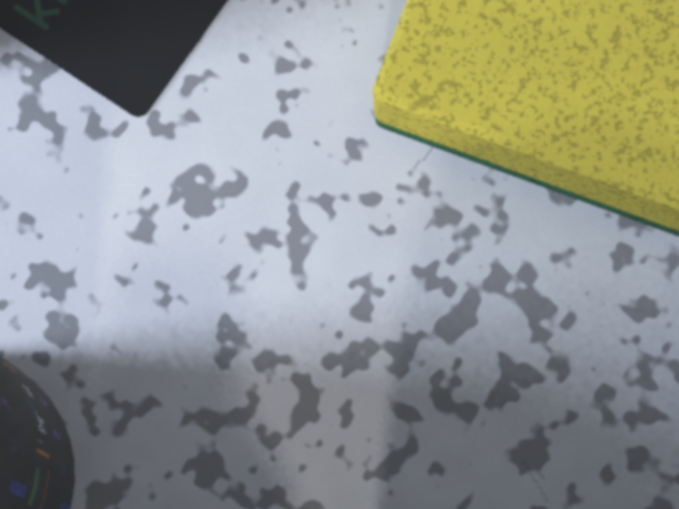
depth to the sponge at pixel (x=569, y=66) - 551 mm
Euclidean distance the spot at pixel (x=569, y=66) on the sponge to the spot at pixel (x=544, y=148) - 22 mm
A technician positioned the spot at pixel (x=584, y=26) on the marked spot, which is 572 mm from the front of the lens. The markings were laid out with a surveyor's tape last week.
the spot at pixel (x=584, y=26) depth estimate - 572 mm
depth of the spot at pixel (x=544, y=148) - 567 mm
